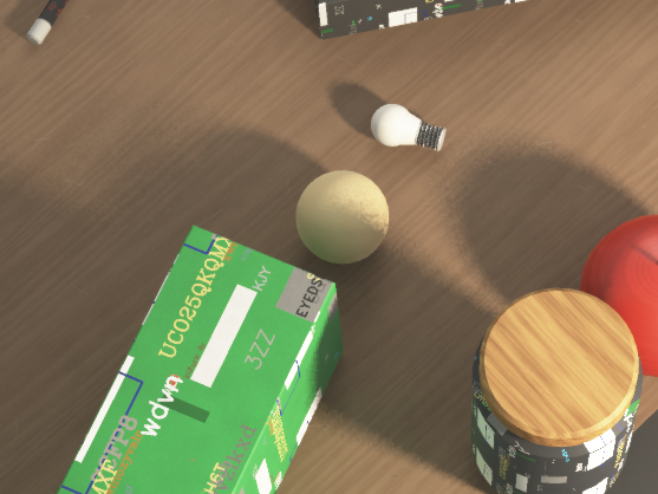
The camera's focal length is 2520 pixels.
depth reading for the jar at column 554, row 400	102.7 centimetres
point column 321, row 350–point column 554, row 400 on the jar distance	12.3 centimetres
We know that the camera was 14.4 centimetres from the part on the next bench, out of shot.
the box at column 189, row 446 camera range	104.8 centimetres
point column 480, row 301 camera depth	116.1 centimetres
